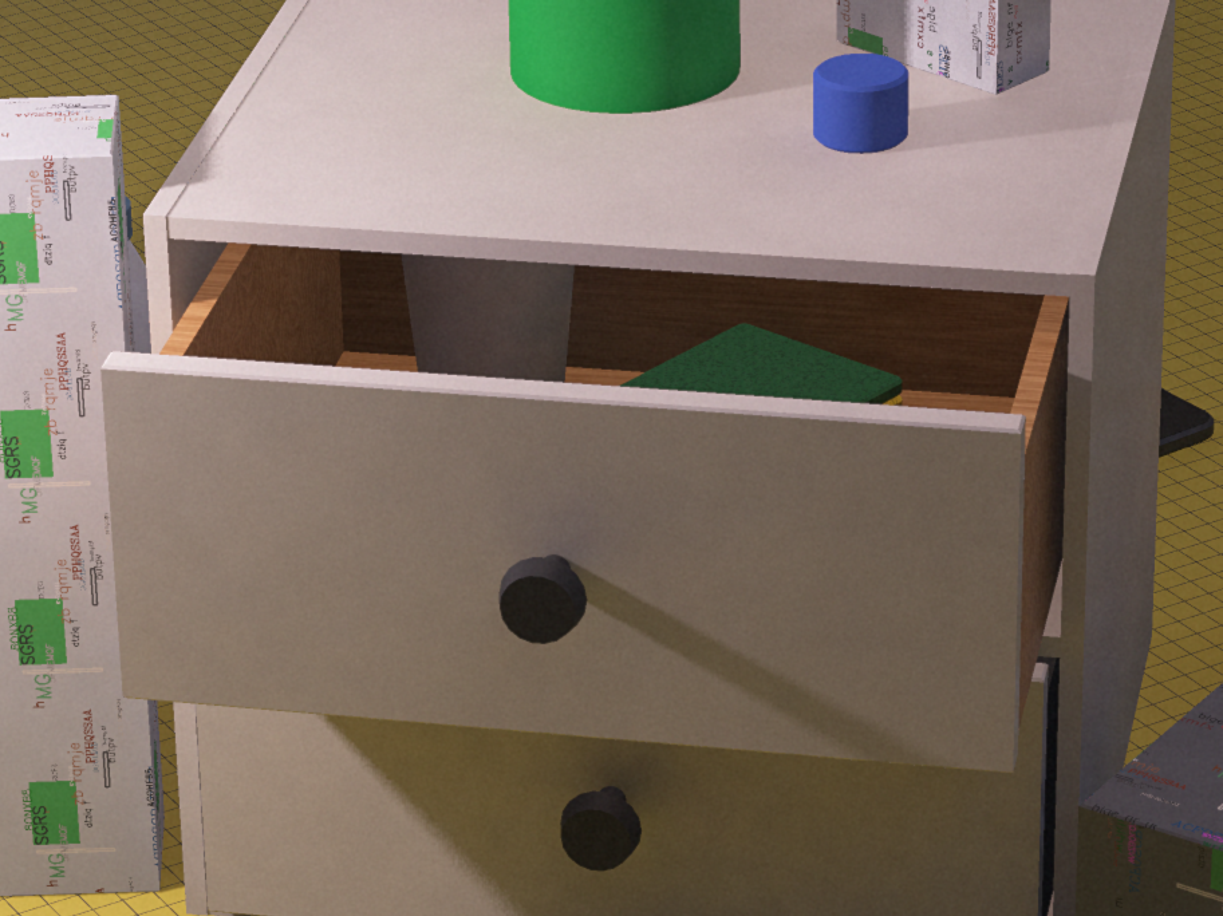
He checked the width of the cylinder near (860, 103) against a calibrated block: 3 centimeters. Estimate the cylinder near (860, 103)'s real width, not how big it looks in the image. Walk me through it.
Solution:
Actual size ≈ 3.0 cm, as given
There's nothing to calculate: the width is 3.0 cm.
